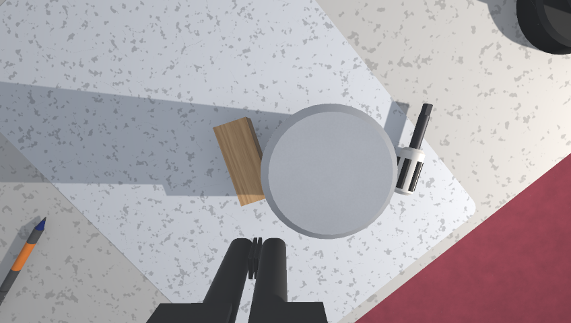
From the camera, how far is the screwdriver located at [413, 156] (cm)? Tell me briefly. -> Roughly 22.2 centimetres.
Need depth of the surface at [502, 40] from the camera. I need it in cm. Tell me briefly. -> Estimated at 23.1 centimetres.
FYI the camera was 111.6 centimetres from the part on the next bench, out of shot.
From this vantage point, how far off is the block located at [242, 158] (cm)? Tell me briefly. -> Approximately 20.7 centimetres.
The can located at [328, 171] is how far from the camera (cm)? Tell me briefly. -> Roughly 11.9 centimetres.
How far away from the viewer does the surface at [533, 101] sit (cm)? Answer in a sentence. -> I'd estimate 23.8 centimetres.
